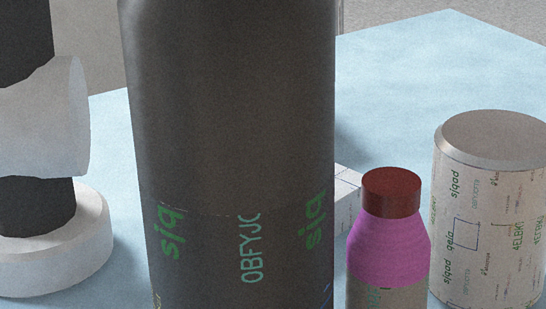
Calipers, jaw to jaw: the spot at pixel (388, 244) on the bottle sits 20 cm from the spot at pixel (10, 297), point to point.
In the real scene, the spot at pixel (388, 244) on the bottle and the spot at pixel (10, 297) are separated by 20 cm, point to point.
